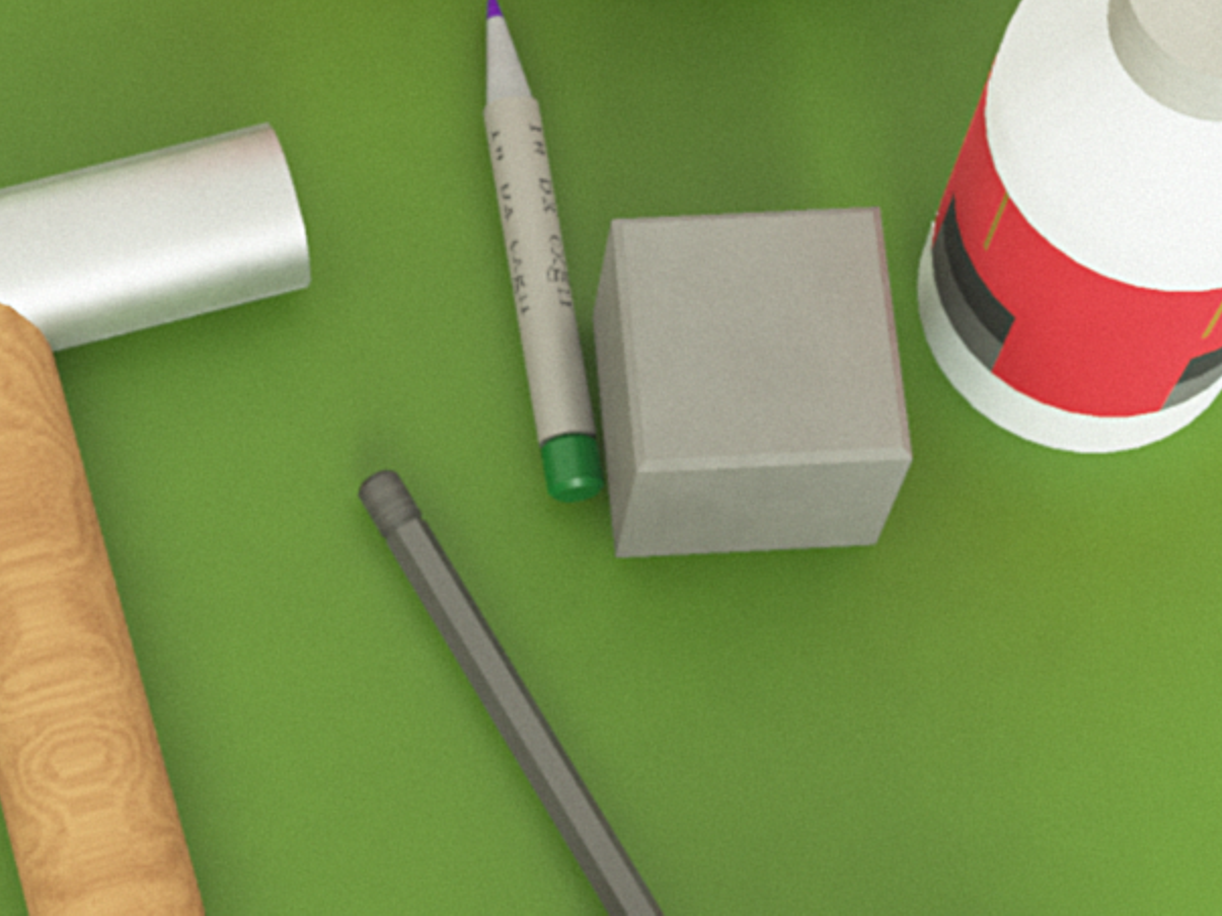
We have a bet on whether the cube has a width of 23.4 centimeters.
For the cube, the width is 4.6 centimeters.
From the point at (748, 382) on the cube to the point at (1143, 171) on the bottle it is 7 centimeters.
